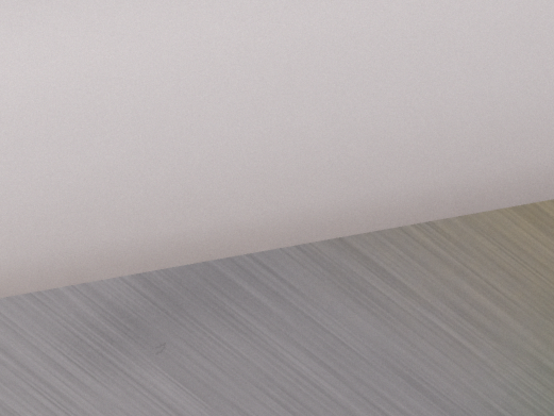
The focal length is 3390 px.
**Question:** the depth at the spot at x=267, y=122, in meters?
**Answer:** roughly 0.458 m

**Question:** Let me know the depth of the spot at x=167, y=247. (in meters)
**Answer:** roughly 0.481 m

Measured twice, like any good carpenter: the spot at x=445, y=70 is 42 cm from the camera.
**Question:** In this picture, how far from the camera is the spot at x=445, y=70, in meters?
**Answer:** 0.42 m

